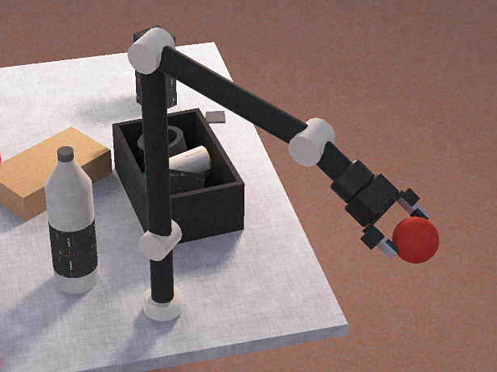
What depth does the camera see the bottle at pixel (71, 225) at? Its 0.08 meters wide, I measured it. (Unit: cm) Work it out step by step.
Real size = 8.0 cm, as given
Edge pixels: (48, 221), (94, 217)
Apparent size = √((94 - 48)² + (221 - 217)²) = 46 px
Focal length ≈ 1190 px
Distance = focal length · real size / apparent size = 1190 · 8.0 / 46 = 207.0 cm
